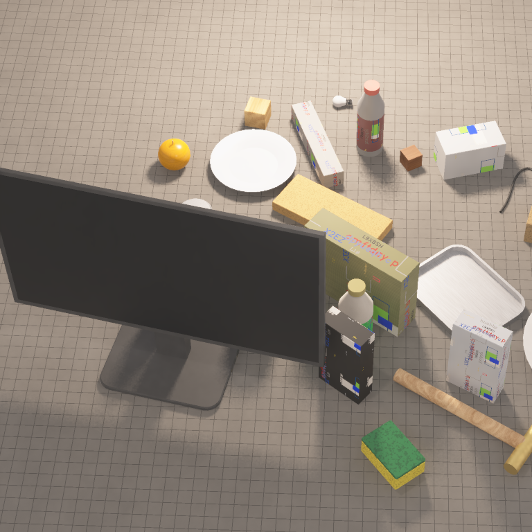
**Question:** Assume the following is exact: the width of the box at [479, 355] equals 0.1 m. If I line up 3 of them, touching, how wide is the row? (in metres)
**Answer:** 0.3

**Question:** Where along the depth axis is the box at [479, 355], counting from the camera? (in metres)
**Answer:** 2.35

